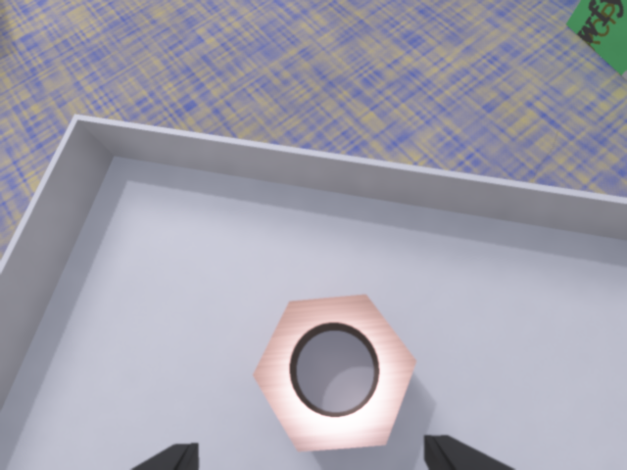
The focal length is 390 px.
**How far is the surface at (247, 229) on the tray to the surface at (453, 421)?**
3.6 in.

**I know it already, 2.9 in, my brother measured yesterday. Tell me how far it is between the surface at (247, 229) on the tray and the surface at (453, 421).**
2.9 in.

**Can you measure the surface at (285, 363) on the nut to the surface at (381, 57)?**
4.3 in.

